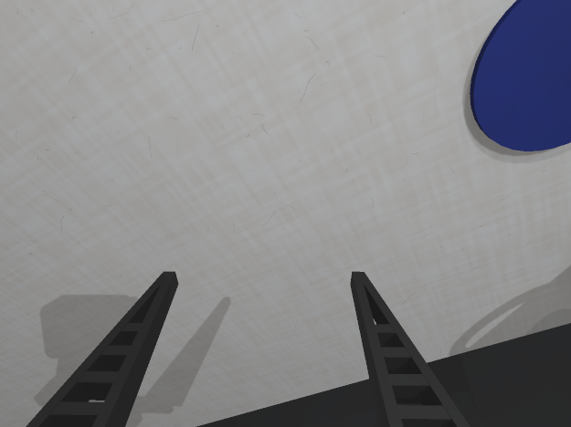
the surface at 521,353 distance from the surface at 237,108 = 60.6 cm.
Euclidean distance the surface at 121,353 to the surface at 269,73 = 14.1 cm.
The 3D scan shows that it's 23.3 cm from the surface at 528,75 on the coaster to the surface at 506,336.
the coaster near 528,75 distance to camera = 16.4 cm.
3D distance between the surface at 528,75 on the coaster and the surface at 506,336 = 23.3 cm.
